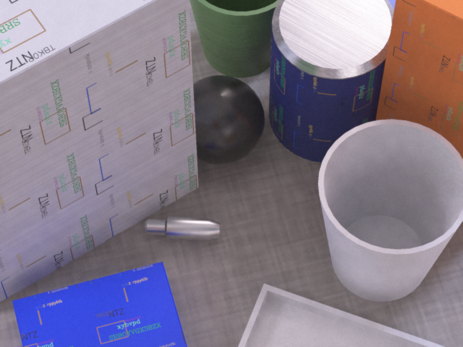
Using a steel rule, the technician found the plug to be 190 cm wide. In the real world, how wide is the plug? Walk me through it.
190 cm can't be right, so I'll go by the picture.
Distance from the camera ≈ 88.3 cm
Edge pixels: (181, 239), (182, 217)
Size in pixels = √((182 - 181)² + (239 - 217)²) = 22 px
Focal length ≈ 1430 px
True size = distance from the camera × size in pixels / focal length = 88.3 × 22 / 1430 = 1.4 cm
